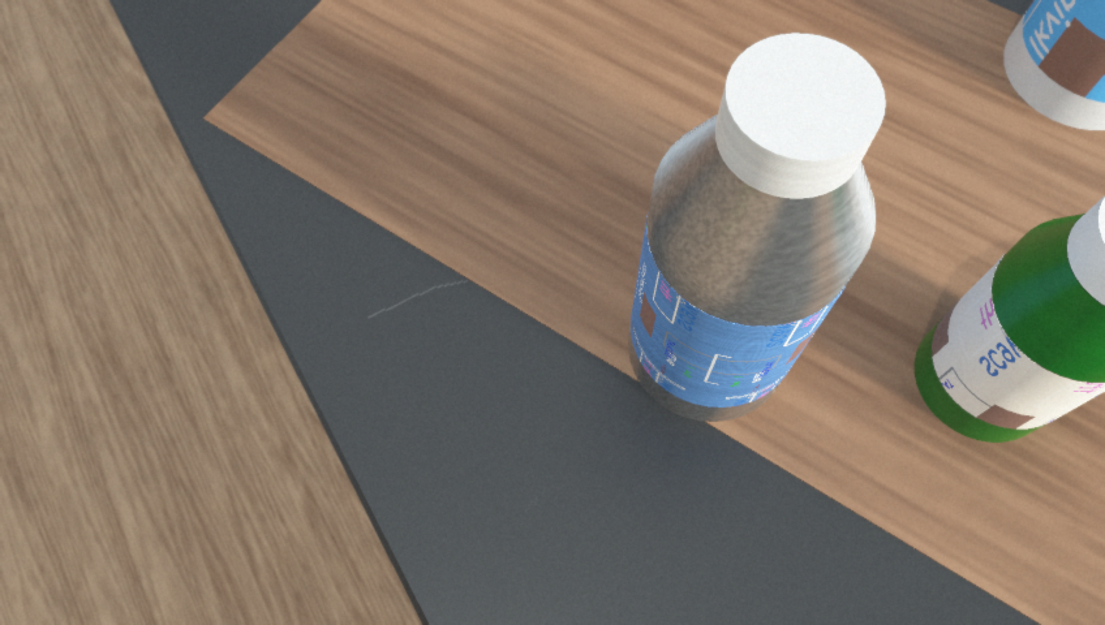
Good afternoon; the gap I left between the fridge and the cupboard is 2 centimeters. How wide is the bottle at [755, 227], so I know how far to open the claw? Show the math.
Depth ~ 19.2 cm
Opposite edges: (660, 163), (845, 286)
Span in pixels = sqrt((845 - 660)**2 + (286 - 163)**2) = 222 px
Focal length ~ 850 px
True span = depth * span in pixels / focal length = 19.2 * 222 / 850 = 5.0 cm
